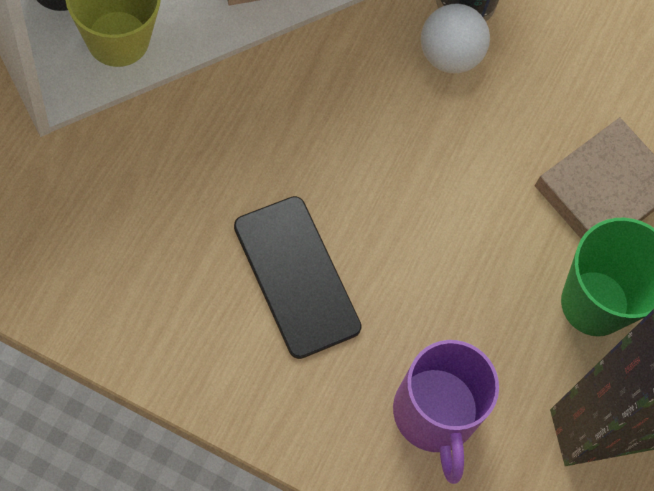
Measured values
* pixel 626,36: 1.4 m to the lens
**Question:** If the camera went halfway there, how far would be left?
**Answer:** 0.7 m

